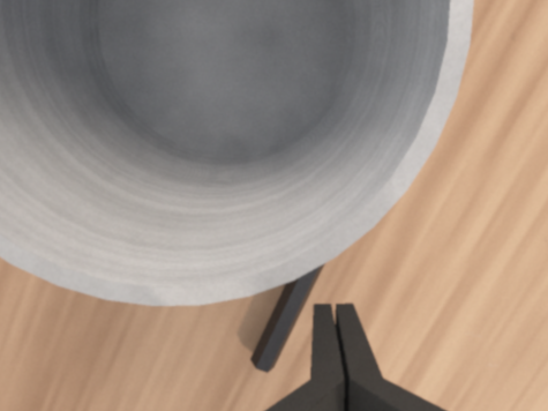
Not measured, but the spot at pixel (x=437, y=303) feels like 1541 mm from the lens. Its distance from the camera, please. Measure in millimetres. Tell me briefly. Maybe 185 mm.
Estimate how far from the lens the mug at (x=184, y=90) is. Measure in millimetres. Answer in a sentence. That's 159 mm.
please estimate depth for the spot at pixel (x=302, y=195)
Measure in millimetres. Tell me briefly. Close to 99 mm.
